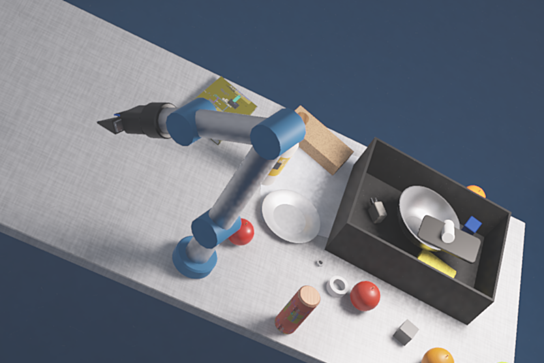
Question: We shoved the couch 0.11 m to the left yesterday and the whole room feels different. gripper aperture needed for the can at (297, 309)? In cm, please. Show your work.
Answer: Depth ≈ 230.2 cm
Edge pixels: (288, 302), (306, 317)
Size in the image = sqrt((306 - 288)^2 + (317 - 302)^2) = 23 px
Focal length ≈ 1080 px
Physical size = depth * size in the image / focal length = 230.2 * 23 / 1080 = 4.9 cm
